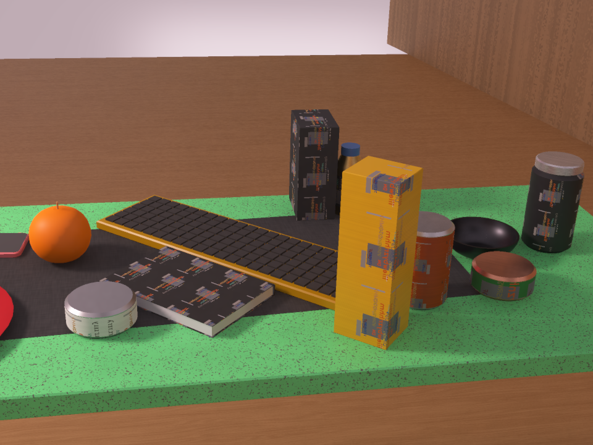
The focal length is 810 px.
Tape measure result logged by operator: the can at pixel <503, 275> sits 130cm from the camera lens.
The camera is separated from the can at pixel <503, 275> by 130cm.
